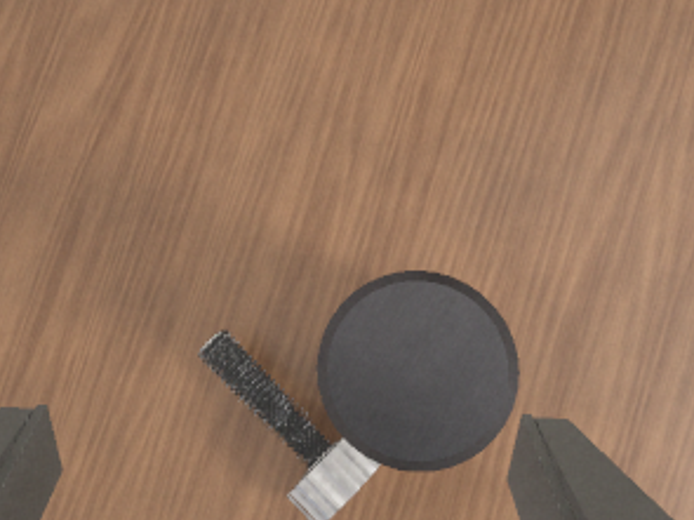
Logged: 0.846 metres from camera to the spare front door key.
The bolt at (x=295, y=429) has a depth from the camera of 0.3 metres.
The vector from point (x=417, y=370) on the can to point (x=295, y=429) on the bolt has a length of 0.11 metres.
